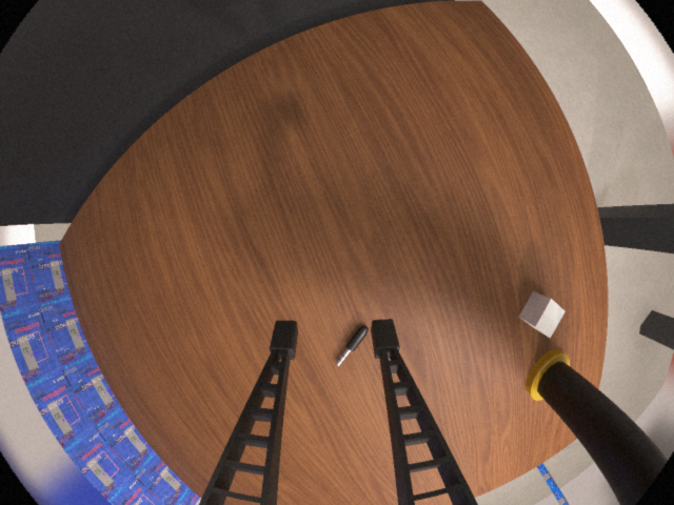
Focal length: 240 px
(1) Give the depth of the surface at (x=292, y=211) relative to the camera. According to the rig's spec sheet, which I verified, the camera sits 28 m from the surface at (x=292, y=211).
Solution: Roughly 28 cm. The 28 m figure must have the wrong number or unit.
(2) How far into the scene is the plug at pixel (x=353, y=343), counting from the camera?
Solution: 27.4 cm.
